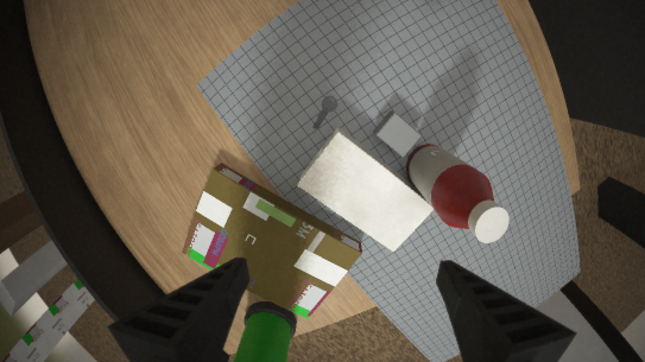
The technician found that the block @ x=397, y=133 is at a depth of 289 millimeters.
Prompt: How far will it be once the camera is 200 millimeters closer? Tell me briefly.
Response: It works out to 89 millimeters.

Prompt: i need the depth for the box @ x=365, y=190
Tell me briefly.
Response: The camera is 297 millimeters from the box @ x=365, y=190.

